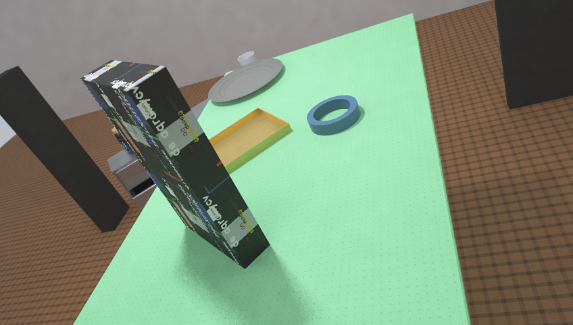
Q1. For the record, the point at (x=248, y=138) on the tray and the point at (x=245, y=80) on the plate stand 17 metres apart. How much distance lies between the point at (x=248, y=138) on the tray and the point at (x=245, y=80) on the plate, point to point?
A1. That 17 metres doesn't fit this picture. I'd estimate 0.337 metres.

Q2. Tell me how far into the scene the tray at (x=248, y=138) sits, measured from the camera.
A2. Approximately 0.929 metres.

